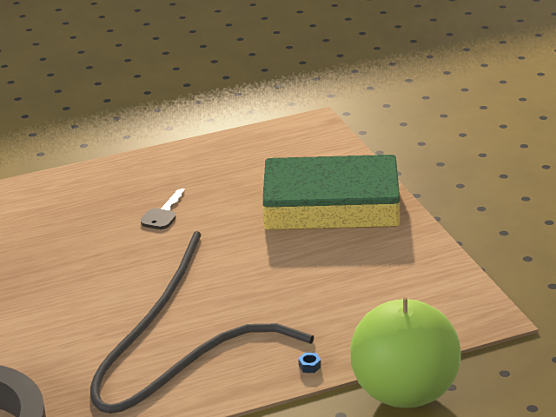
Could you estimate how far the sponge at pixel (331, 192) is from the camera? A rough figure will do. 1.04 metres
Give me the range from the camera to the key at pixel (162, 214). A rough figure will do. 1.08 metres
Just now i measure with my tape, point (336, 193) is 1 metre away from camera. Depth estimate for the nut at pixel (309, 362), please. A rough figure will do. 0.88 metres
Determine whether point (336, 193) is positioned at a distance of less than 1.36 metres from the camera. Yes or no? Yes
